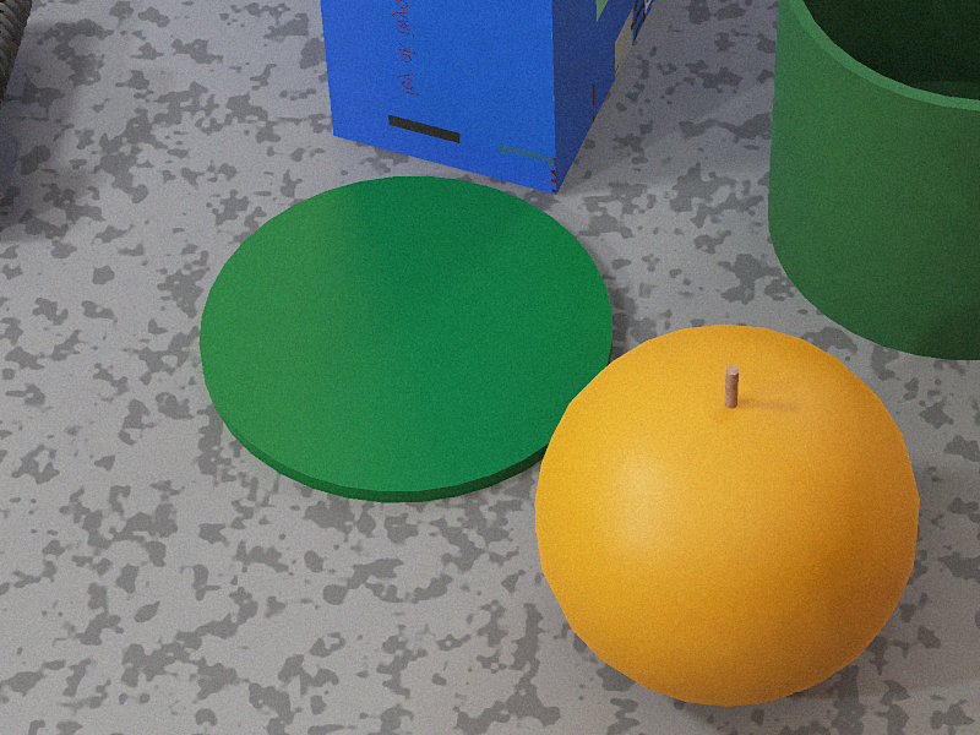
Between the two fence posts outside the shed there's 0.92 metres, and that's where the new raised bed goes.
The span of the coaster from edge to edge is 0.09 metres.
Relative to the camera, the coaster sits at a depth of 0.72 metres.
